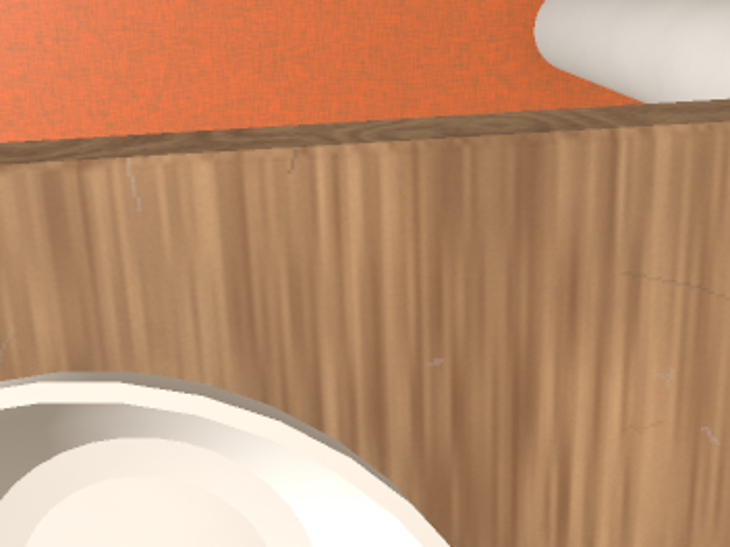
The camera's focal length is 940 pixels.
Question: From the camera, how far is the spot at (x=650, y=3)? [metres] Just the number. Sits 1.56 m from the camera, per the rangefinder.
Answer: 1.56

